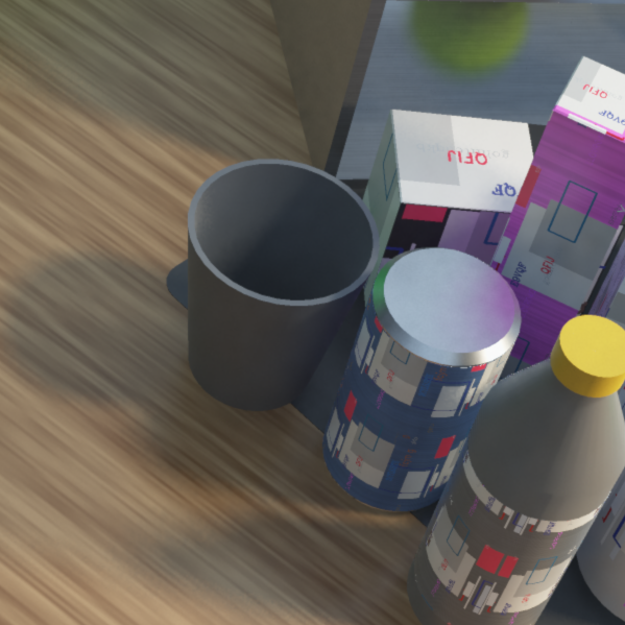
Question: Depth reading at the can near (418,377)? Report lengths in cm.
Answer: 77.3

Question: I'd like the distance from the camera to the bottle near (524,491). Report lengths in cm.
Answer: 71.9

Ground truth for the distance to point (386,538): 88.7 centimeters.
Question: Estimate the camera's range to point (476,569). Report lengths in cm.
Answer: 80.5

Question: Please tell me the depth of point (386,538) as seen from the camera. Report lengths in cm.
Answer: 88.7

